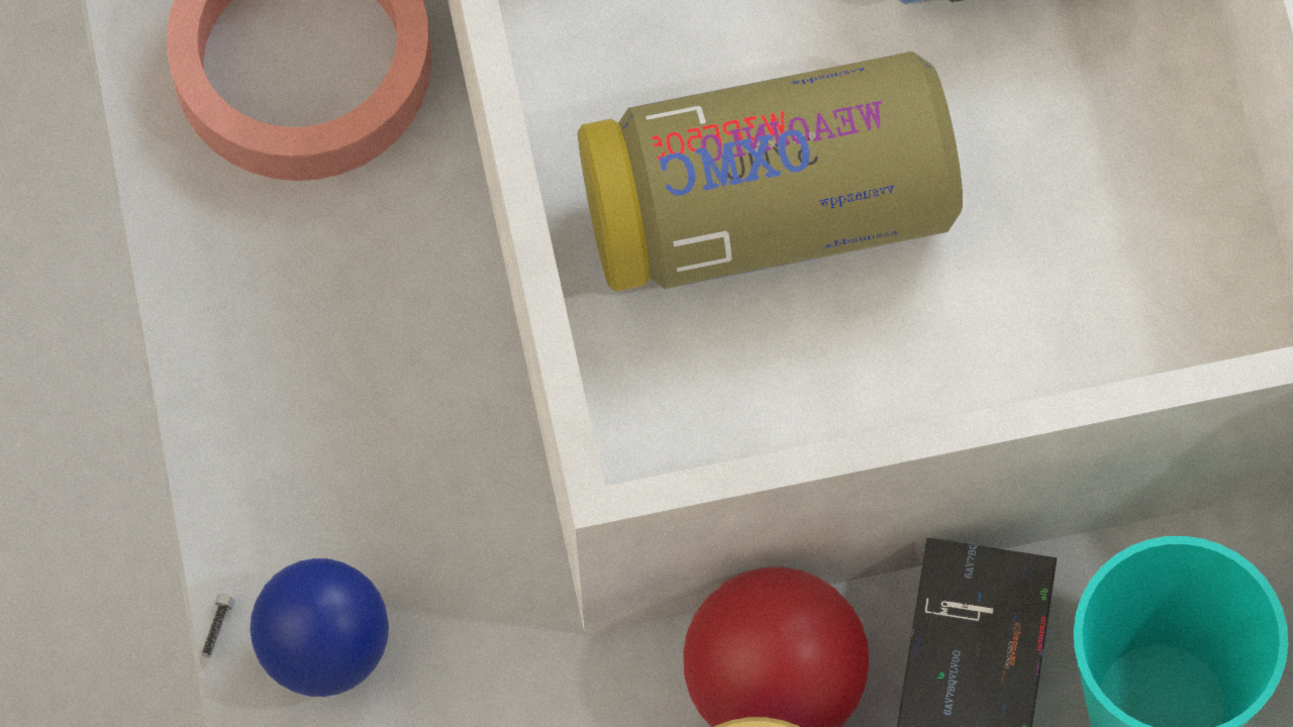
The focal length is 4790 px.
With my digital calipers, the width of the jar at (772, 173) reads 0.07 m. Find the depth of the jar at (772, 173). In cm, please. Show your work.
Actual span ≈ 7.0 cm (from the question)
Endpoints: (754, 83), (790, 262)
Apparent span = √((790 - 754)² + (262 - 83)²) = 183 px
Depth = focal length × actual span / apparent span = 4790 × 7.0 / 183 = 183.2 cm
